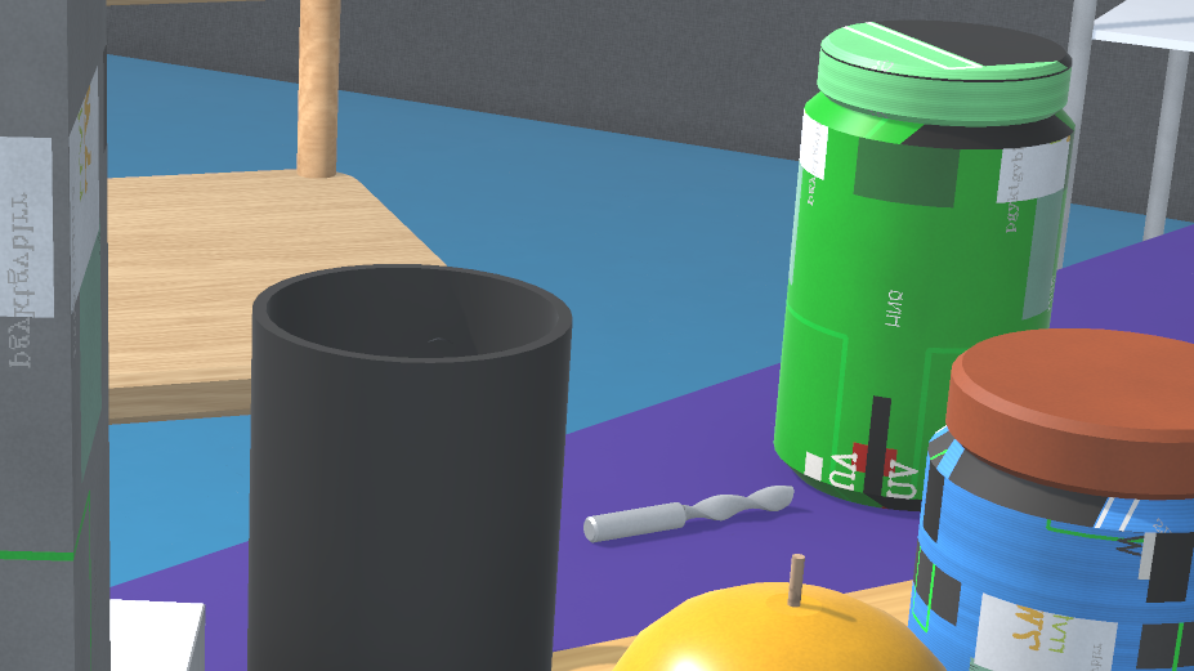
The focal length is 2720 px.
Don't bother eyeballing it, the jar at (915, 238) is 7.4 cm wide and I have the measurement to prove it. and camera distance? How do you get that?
Physical span ≈ 7.4 cm (given)
Edge pixels: (791, 252), (1055, 278)
Span in the image = √((1055 - 791)² + (278 - 252)²) = 265 px
Depth = focal length × physical span / span in the image = 2720 × 7.4 / 265 = 76.0 cm
